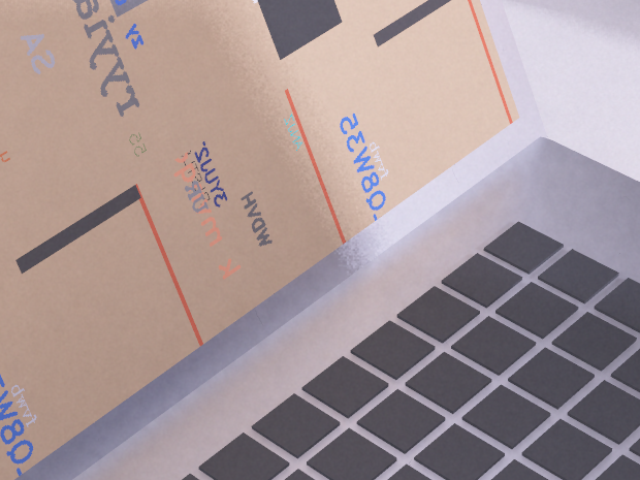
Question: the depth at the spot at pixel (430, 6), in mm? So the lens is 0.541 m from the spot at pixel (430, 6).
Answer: 541

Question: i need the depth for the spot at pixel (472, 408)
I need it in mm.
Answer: 483

